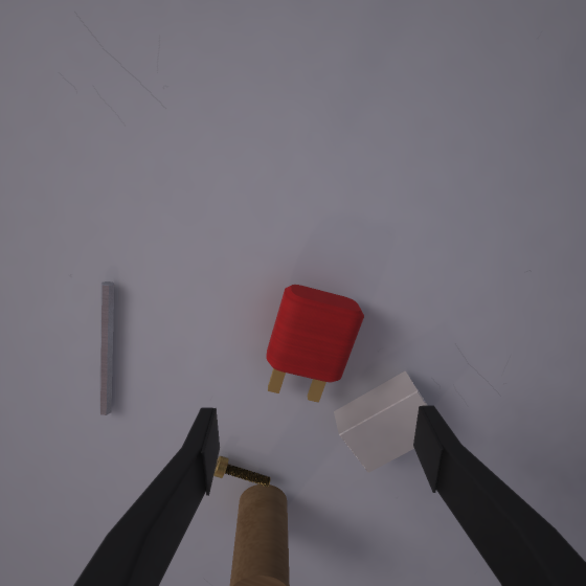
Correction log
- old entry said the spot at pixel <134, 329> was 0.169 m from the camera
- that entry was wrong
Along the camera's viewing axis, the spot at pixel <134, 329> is 0.198 m out.
